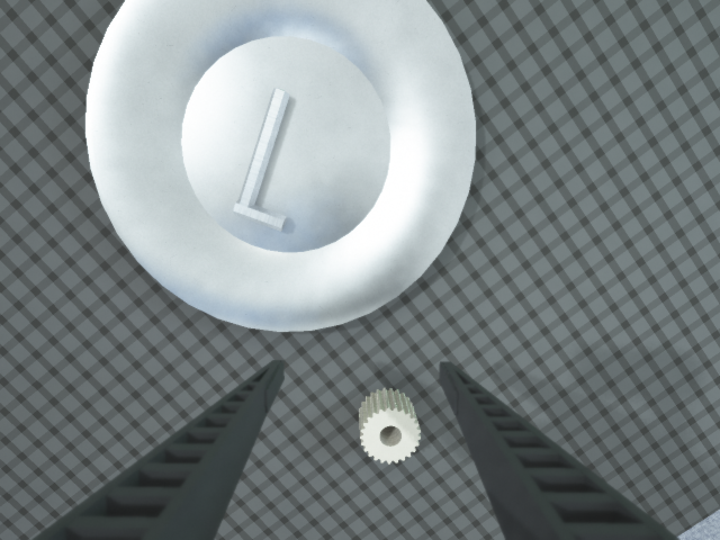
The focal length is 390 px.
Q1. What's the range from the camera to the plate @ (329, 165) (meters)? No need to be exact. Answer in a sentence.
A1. The camera is separated from the plate @ (329, 165) by 0.2 m.

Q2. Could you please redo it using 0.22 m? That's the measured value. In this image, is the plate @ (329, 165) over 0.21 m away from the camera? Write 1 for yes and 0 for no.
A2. 1

